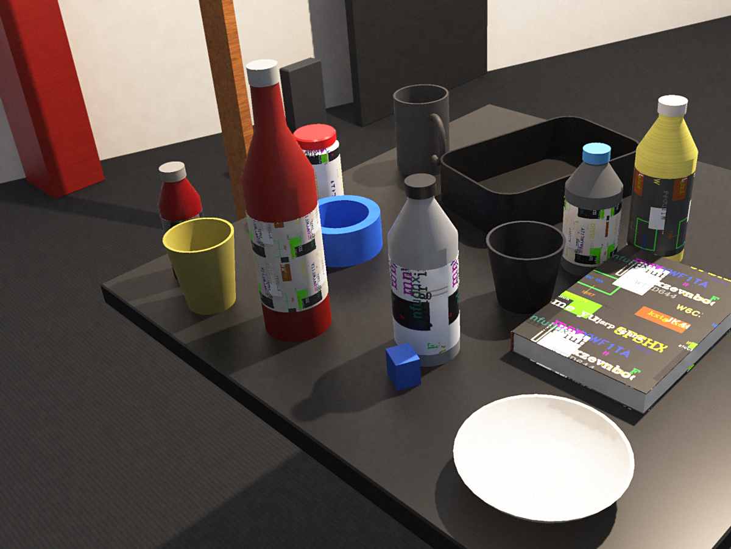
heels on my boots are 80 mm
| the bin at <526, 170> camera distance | 1244 mm. |
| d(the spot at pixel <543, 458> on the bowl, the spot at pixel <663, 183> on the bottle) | 373 mm. |
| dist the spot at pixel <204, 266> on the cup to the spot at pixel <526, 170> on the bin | 535 mm. |
